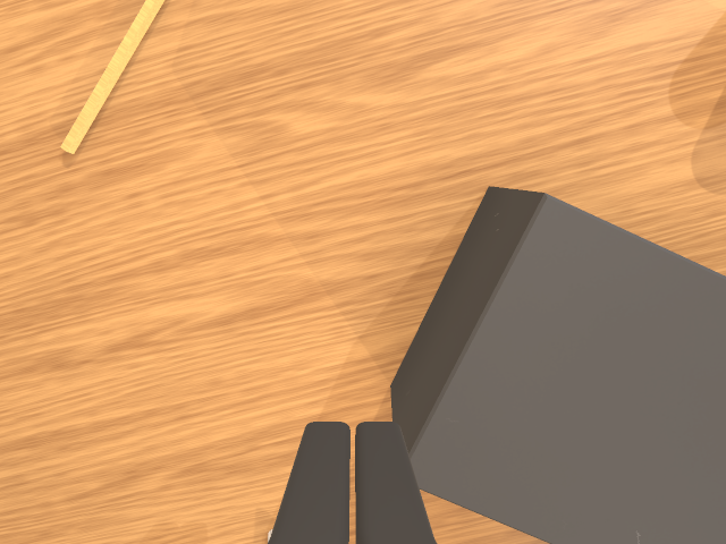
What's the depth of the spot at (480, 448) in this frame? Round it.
12 cm.
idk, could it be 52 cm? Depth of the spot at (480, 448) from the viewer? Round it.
It's 12 cm away.
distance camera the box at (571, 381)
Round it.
About 12 cm.
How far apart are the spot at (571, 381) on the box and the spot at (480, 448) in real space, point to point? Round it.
Looks like 3 cm.
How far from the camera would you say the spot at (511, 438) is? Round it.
That's 12 cm.
